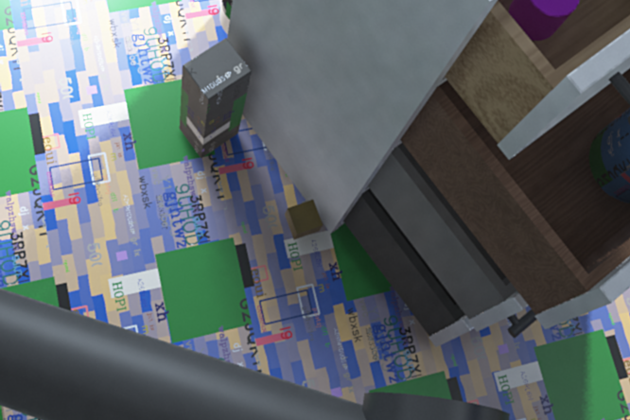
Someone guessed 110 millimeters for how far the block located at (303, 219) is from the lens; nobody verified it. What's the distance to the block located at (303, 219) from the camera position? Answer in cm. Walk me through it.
True span ≈ 3.1 cm
Edge pixels: (289, 224), (318, 214)
Span in the image = sqrt((318 - 289)^2 + (224 - 214)^2) = 31 px
Focal length ≈ 1070 px
Distance = focal length * true span / span in the image = 1070 * 3.1 / 31 = 107.0 cm
